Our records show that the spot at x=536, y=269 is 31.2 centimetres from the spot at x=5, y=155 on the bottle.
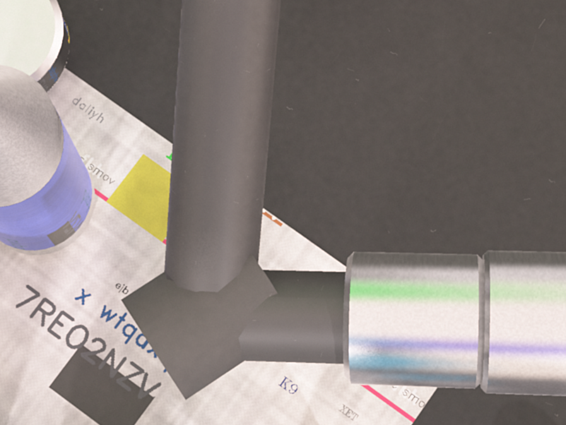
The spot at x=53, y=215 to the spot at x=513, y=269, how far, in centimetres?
31 centimetres.
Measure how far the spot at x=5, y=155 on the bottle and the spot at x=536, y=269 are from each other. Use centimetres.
31.2 centimetres.
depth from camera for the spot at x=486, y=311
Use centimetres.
74.6 centimetres.
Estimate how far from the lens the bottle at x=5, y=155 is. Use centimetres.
76.4 centimetres.
